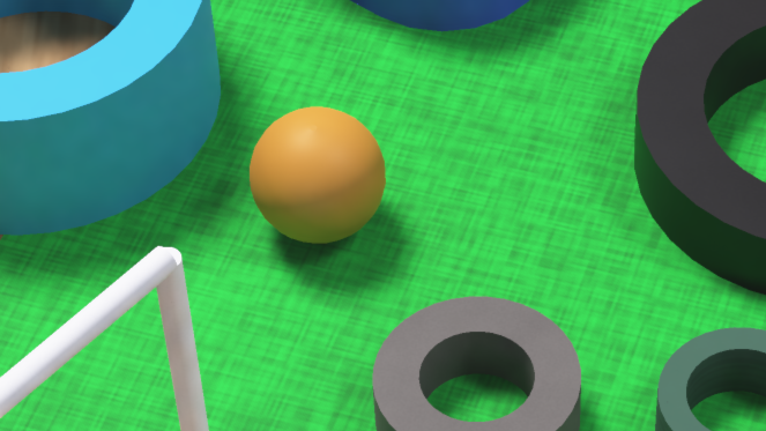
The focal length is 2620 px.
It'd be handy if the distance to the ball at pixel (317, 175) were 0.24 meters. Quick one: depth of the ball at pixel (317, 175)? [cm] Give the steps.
Actual size ≈ 3.9 cm
Edges: (269, 126), (365, 223)
Size in the image = √((365 - 269)² + (223 - 126)²) = 136 px
Depth = focal length · actual size / size in the image = 2620 · 3.9 / 136 = 75.1 cm
